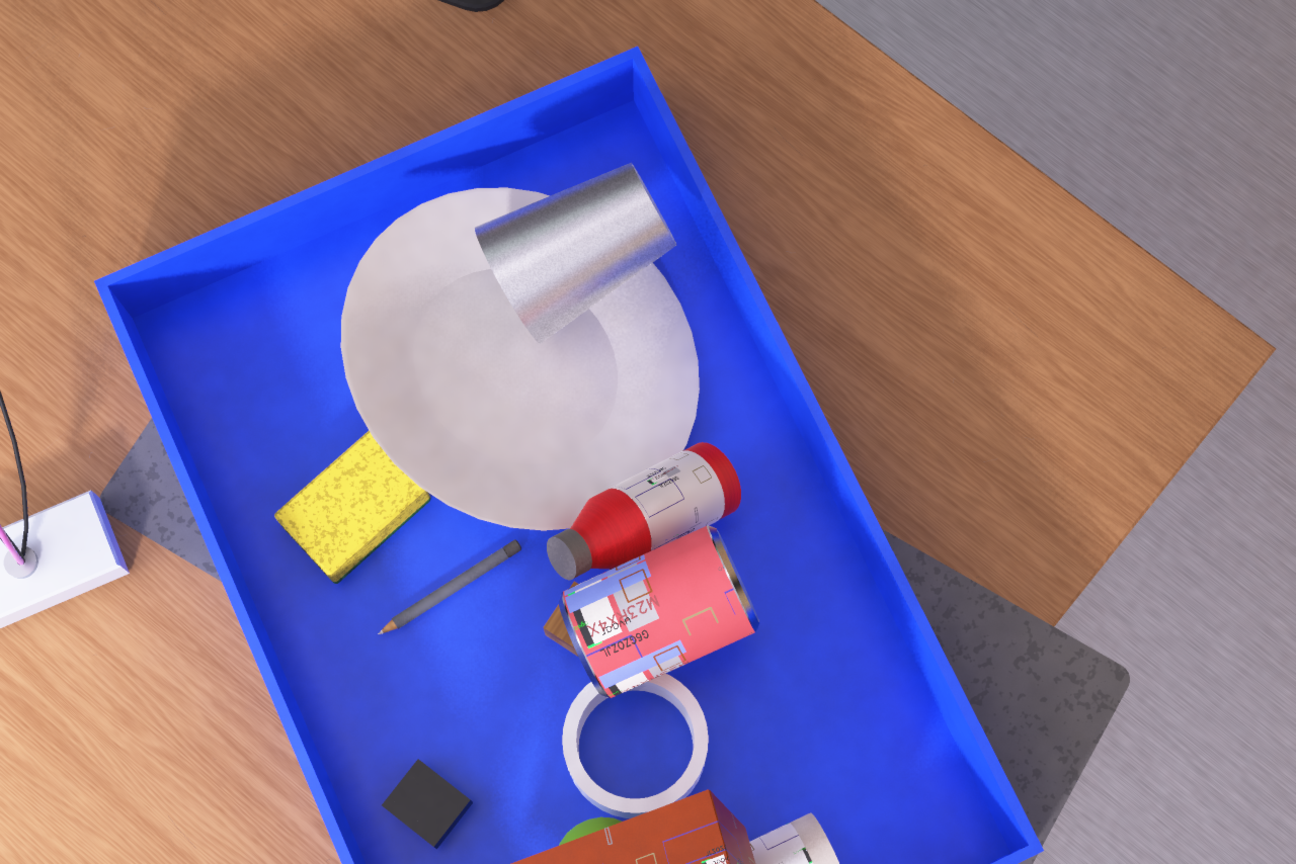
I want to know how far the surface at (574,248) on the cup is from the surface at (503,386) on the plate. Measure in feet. Around 0.4 ft.
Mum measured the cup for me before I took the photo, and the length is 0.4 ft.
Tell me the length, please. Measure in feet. 0.4 ft.
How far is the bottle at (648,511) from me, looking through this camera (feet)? Around 5 ft.
